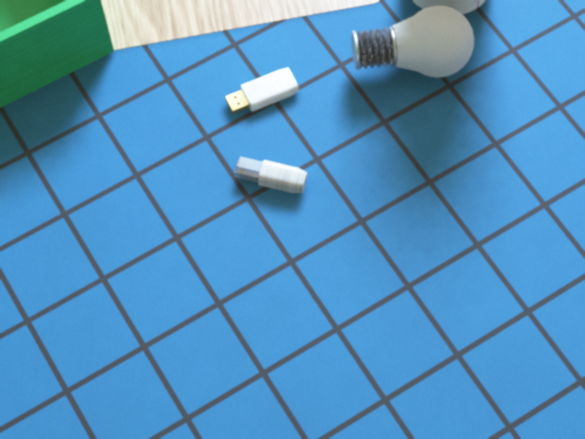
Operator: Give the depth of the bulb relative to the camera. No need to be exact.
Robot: Around 0.74 m
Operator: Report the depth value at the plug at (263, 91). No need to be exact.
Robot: Around 0.76 m
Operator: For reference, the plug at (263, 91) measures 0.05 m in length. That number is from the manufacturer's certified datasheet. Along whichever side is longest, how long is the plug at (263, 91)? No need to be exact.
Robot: 0.05 m
